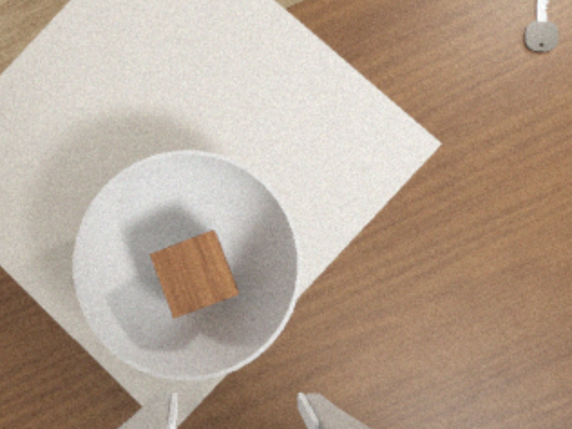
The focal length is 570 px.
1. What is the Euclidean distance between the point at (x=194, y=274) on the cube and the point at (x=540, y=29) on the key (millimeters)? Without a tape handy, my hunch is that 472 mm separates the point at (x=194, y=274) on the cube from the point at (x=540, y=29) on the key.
367 mm
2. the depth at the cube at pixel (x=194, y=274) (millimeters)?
438 mm
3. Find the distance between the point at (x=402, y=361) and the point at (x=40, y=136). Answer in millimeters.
377 mm
